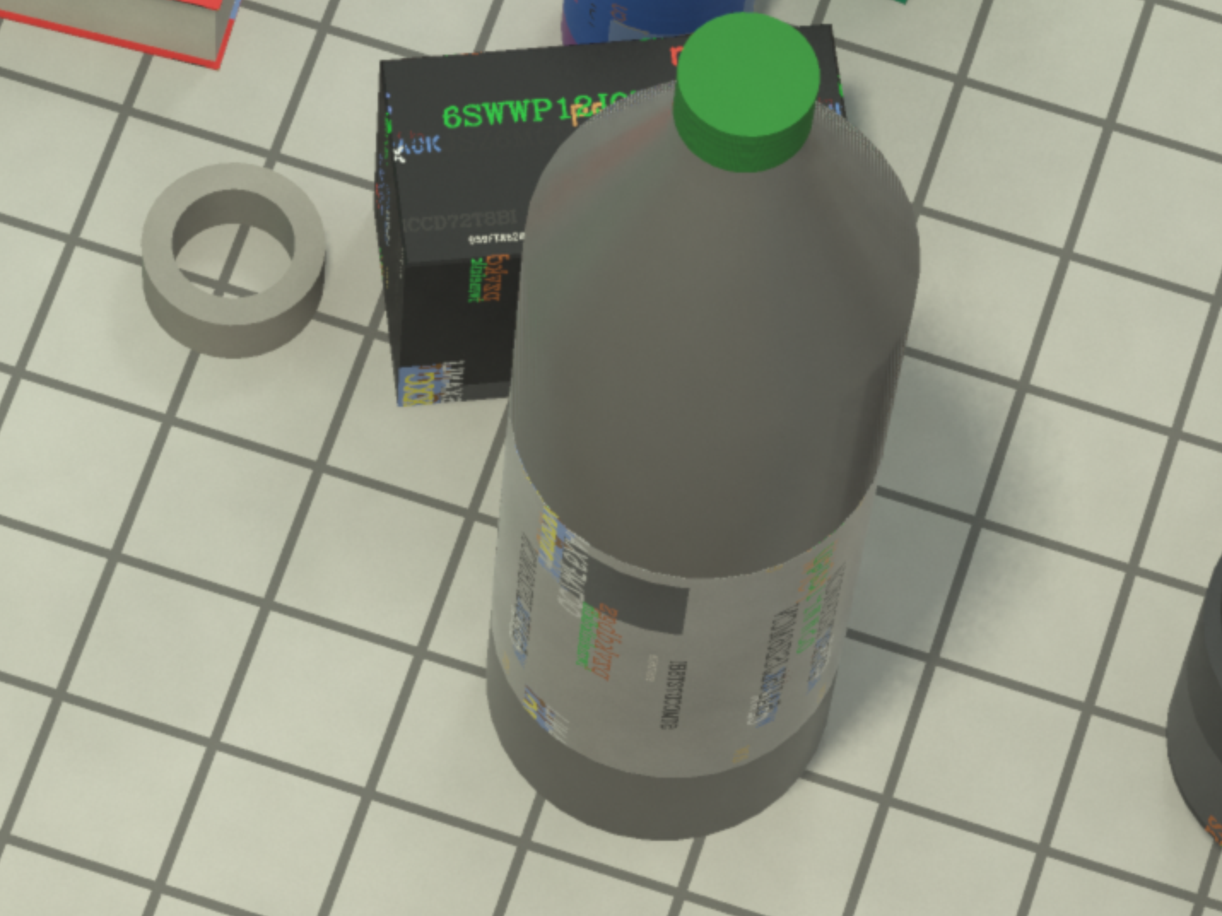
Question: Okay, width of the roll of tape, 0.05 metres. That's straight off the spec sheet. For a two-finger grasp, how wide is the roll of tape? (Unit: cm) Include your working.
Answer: True size = 5.0 cm, as given
No estimate is needed, so the answer is 5.0 cm.
